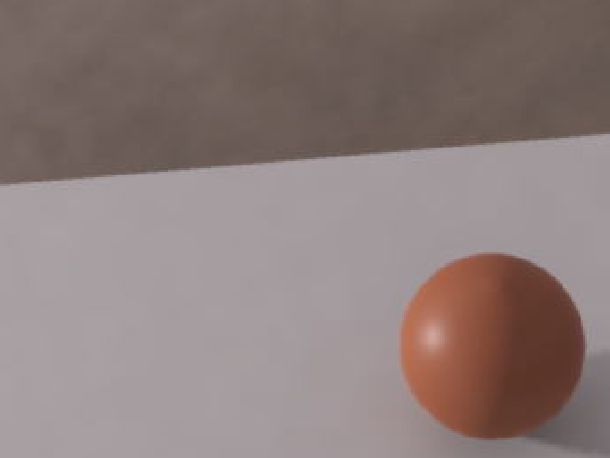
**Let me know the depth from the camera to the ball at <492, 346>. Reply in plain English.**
About 351 mm from the camera.

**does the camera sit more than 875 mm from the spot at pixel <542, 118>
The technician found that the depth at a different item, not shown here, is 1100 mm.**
yes

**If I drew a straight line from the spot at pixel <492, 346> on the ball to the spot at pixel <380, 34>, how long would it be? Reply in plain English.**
About 631 mm apart.

